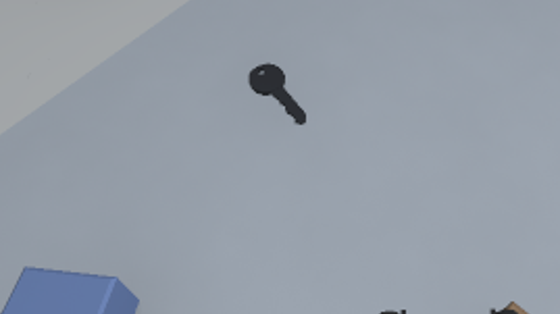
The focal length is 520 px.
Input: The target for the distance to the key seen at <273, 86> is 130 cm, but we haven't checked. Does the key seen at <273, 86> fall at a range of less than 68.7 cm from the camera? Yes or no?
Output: yes
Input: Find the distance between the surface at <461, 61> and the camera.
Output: Estimated at 27.9 cm.
